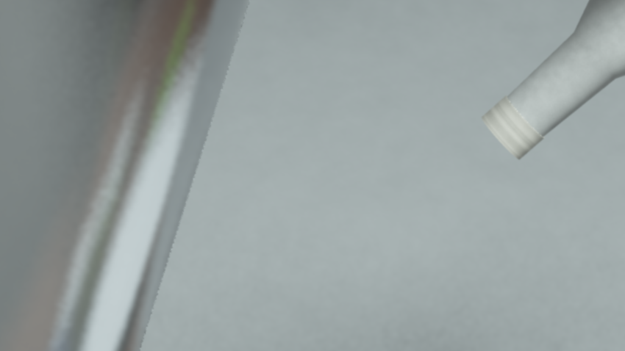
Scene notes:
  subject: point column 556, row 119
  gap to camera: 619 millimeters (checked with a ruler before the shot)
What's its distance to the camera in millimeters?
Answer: 619 millimeters
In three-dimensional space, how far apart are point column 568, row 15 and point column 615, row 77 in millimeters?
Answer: 1582 millimeters
